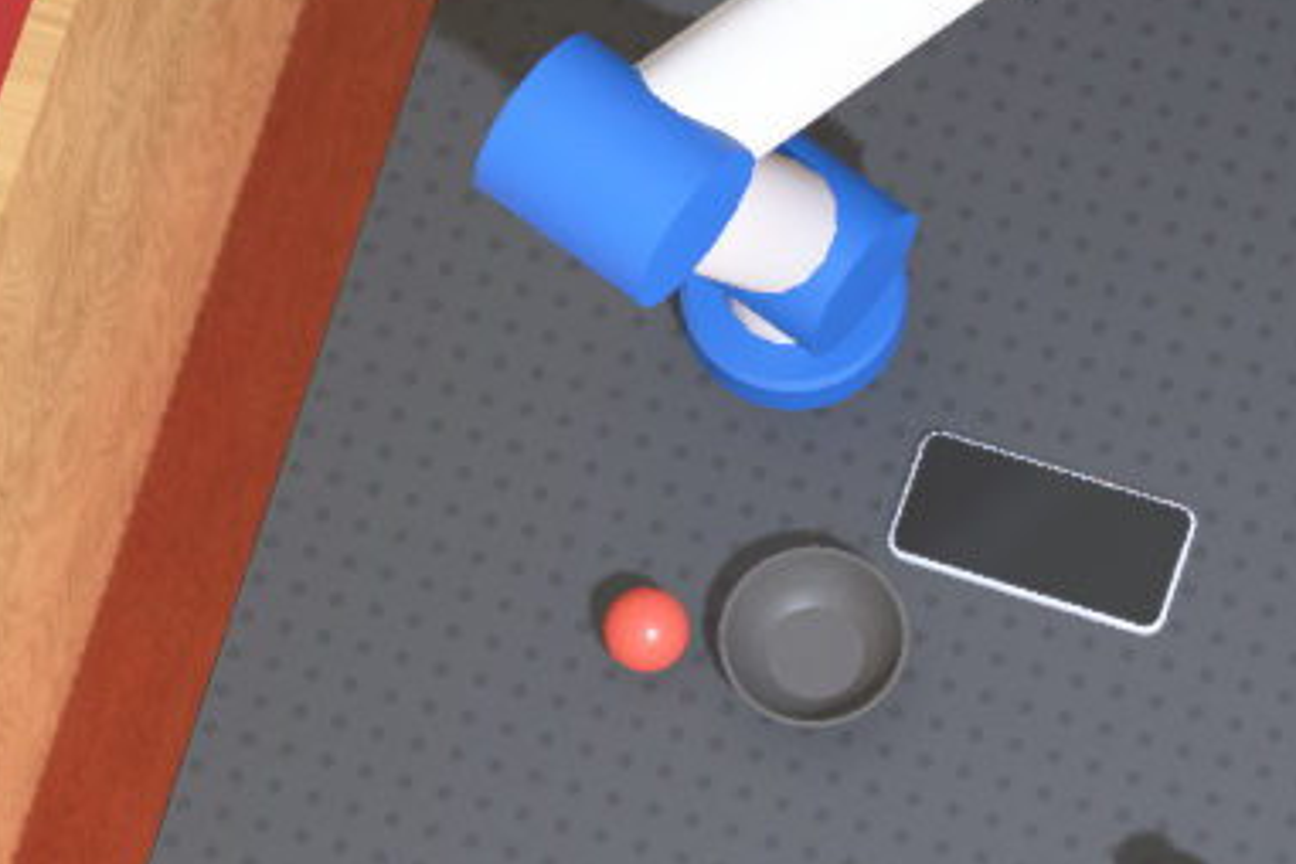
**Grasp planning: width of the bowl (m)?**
Approximately 0.09 m

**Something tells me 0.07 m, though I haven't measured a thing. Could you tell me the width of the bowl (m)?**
Approximately 0.09 m

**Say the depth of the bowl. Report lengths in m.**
Approximately 4 m

